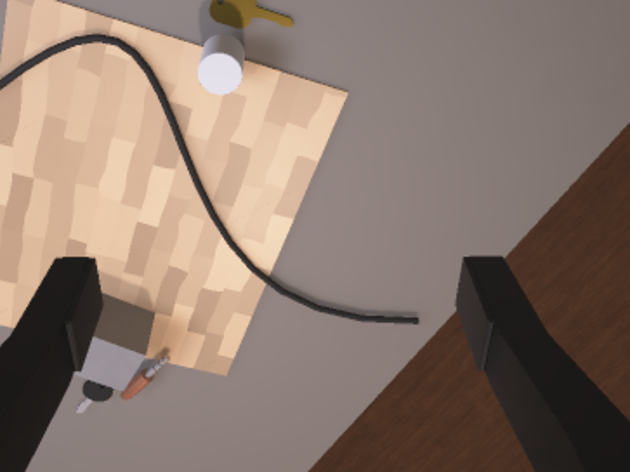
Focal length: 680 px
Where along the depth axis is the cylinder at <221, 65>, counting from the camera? approx. 39.2 centimetres
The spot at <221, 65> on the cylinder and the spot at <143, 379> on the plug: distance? approx. 30.9 centimetres
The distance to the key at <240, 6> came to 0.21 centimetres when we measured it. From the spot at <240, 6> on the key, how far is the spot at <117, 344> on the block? approx. 26.7 centimetres
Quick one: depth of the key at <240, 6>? Roughly 40.2 centimetres. The 0.21 centimetres figure must have the wrong number or unit.
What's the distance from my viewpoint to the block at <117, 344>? approx. 50.9 centimetres
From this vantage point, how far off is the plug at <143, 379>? approx. 58.4 centimetres
